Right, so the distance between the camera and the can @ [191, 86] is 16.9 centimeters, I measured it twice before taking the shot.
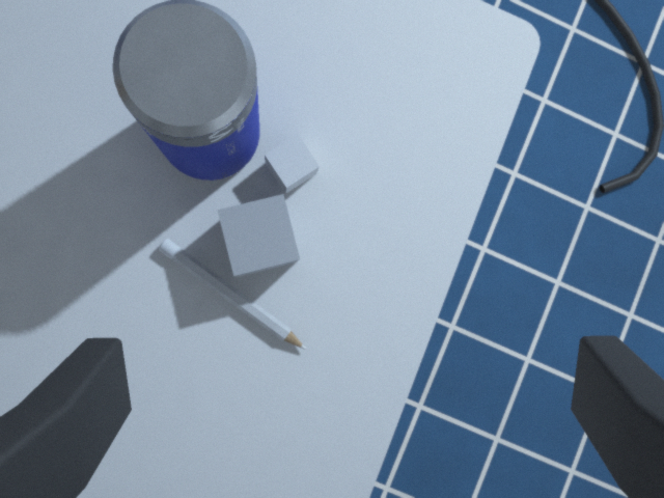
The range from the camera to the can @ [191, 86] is 16.9 centimeters.
